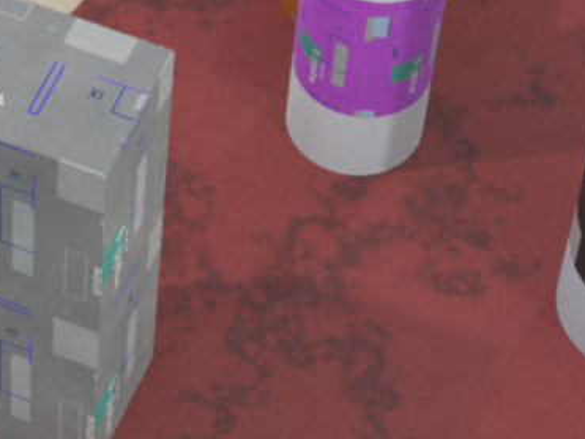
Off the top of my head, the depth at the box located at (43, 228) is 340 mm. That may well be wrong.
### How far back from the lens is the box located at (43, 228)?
1216 mm

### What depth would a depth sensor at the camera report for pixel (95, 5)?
1483 mm

